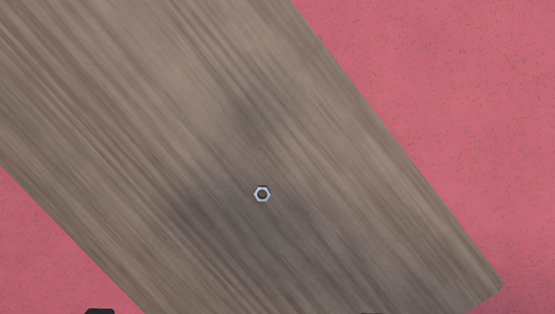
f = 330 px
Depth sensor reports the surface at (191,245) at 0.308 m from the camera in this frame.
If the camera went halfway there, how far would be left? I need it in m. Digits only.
0.154
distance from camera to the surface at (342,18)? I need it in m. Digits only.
0.267
